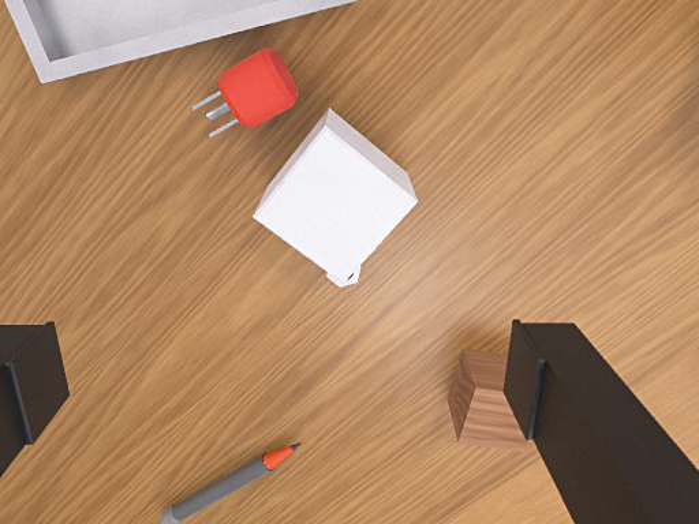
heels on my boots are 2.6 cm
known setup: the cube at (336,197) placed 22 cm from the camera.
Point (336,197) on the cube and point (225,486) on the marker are 20.8 cm apart.
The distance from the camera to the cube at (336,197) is 22 cm.
